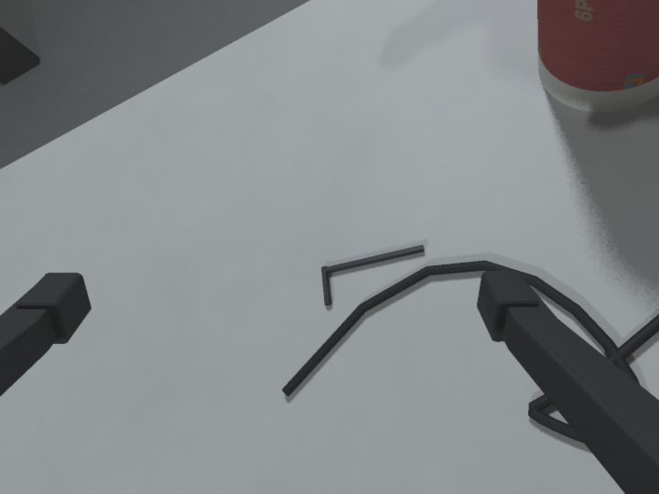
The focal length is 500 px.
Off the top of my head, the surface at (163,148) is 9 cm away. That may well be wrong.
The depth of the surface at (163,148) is 32 cm.
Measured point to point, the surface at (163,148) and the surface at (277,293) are 13 cm apart.
